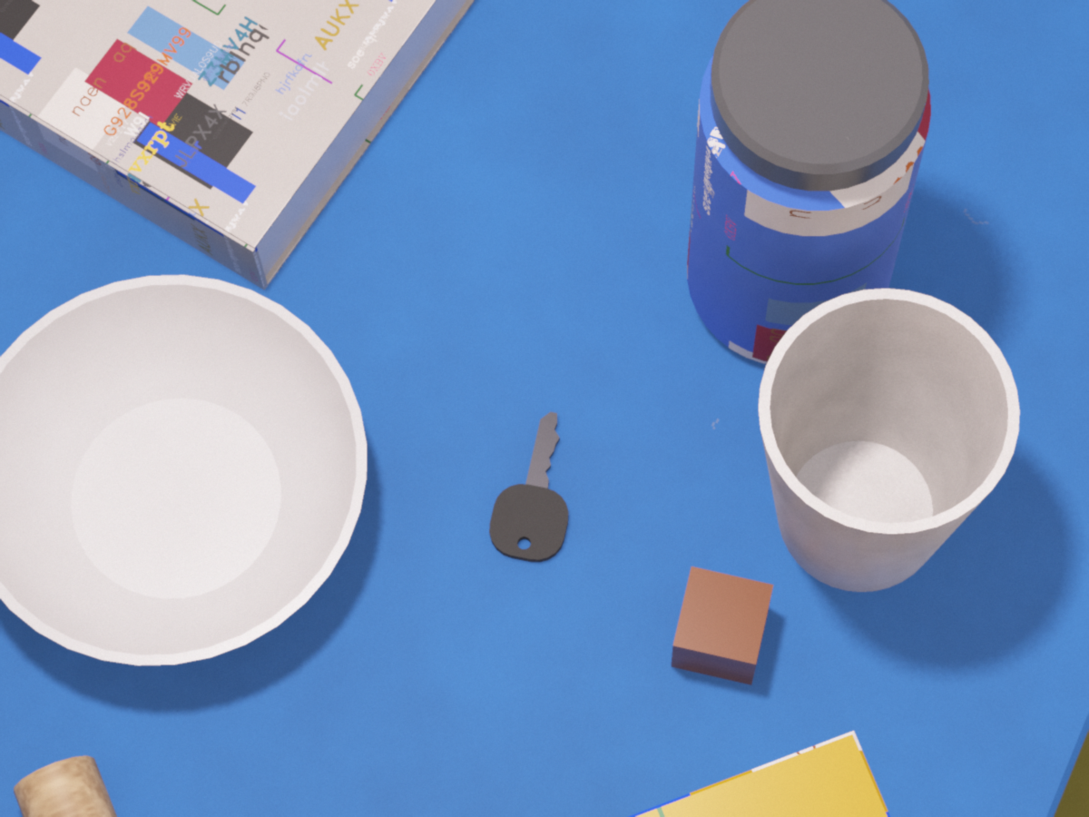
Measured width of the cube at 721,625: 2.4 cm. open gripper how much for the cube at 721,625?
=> 2.4 cm
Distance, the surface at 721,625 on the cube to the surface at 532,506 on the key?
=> 7.2 cm
